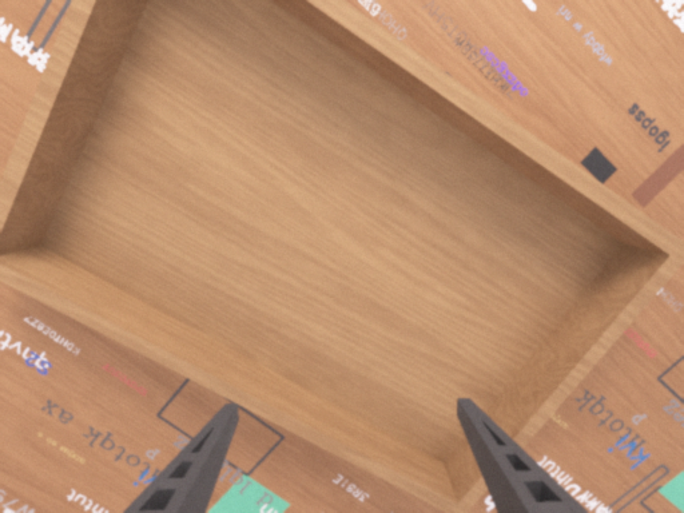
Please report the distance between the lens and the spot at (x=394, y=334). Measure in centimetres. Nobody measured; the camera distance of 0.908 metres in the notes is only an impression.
19.1 cm
